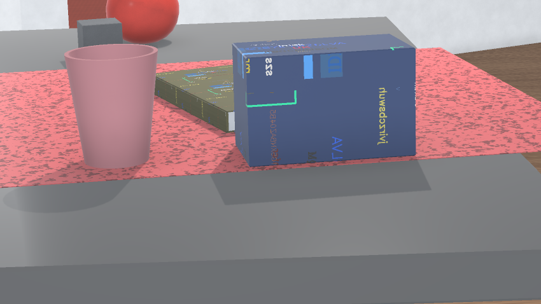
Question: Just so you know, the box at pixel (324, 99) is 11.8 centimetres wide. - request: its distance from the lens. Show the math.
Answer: Real size = 11.8 cm (given)
Edges: (234, 105), (415, 94)
Apparent size = √((415 - 234)² + (105 - 94)²) = 181 px
Focal length ≈ 1220 px
Depth = focal length · real size / apparent size = 1220 · 11.8 / 181 = 79.5 cm
